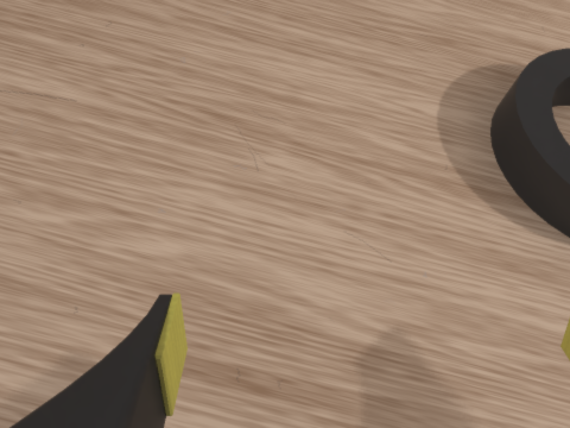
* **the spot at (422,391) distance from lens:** 18.8 cm
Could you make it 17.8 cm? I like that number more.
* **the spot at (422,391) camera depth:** 18.8 cm
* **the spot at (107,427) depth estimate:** 7.9 cm
